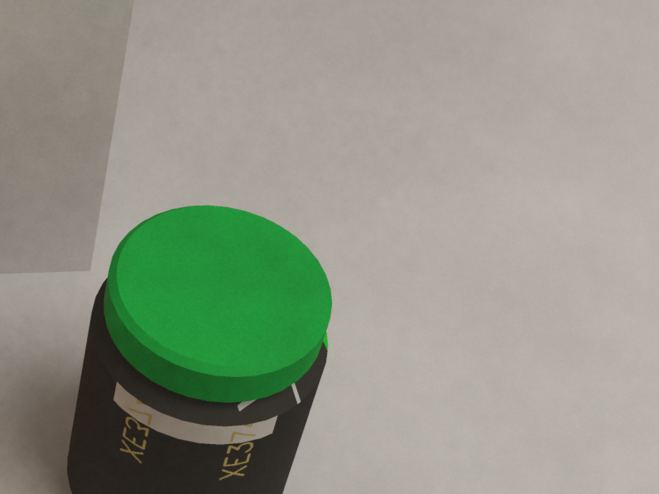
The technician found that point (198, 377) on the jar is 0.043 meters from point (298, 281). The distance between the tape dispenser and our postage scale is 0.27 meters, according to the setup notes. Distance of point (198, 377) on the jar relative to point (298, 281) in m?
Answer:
0.043 meters
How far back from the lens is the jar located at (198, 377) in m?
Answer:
0.442 meters
